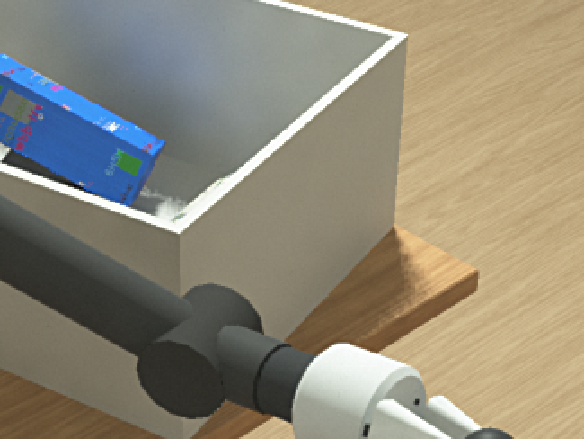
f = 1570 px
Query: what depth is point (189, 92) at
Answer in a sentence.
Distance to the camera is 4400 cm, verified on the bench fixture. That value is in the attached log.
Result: It looks closer to 167.9 cm, so I'd double-check that 4400 cm.
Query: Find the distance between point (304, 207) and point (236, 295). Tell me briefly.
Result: About 27.3 cm apart.
